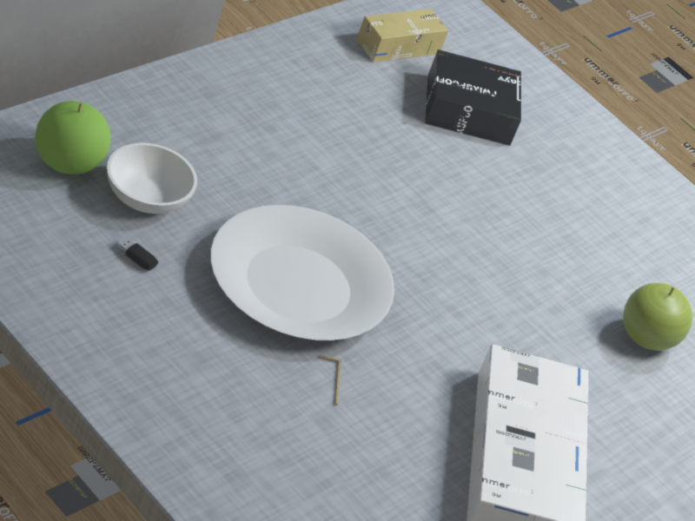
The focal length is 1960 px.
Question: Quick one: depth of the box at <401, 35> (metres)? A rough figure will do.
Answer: Maybe 2.1 m.

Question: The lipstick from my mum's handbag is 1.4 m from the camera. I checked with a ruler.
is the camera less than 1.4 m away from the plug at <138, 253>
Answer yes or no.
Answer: no

